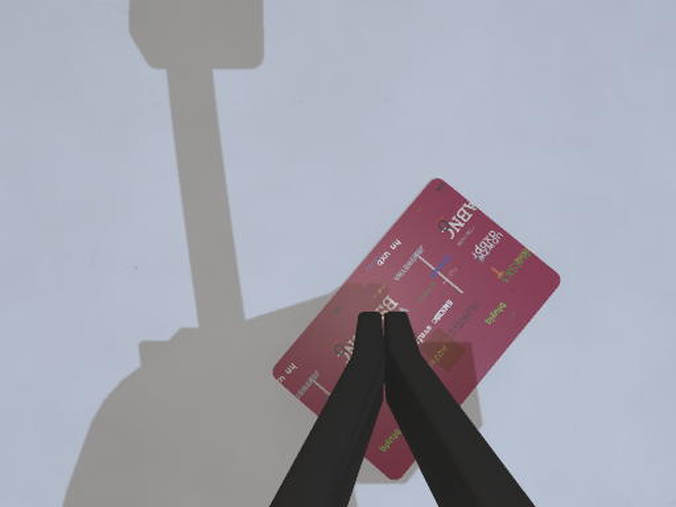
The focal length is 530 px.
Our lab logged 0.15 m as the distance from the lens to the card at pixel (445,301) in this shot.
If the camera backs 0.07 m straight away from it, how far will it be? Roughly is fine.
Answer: 0.22 m
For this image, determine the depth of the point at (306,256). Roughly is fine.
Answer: 0.15 m
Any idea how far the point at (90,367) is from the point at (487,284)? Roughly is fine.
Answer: 0.12 m
